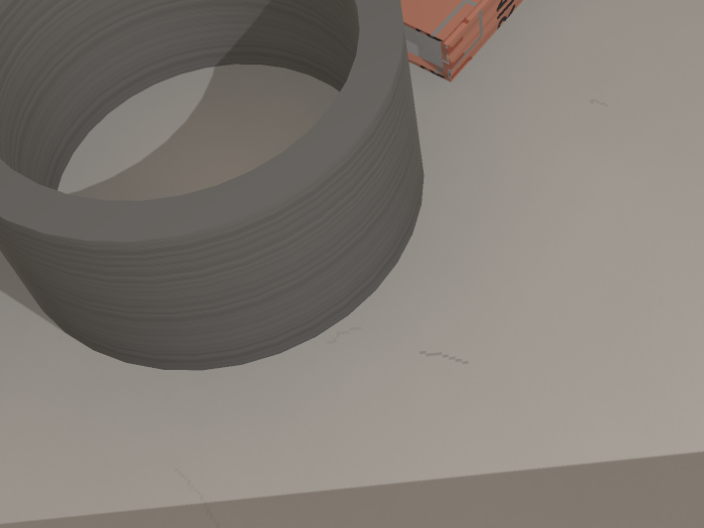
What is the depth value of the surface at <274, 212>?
Maybe 205mm.
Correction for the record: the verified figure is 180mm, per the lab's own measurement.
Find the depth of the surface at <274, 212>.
The stated value is 180mm.
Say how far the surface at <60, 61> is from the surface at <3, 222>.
56mm
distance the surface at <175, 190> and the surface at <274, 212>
Straight line: 61mm.
